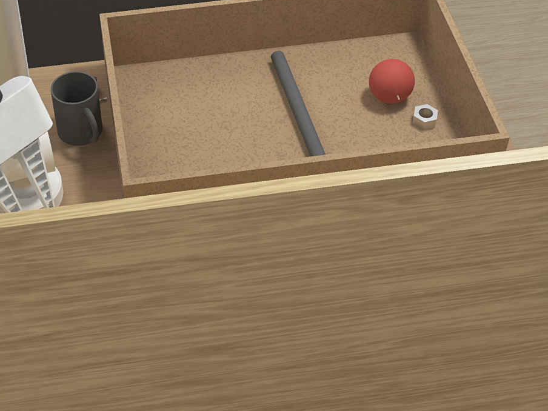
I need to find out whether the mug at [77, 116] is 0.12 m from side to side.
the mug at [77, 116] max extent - 0.13 m
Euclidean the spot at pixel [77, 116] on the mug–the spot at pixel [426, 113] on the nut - 0.6 m
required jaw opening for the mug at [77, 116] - 0.08 m
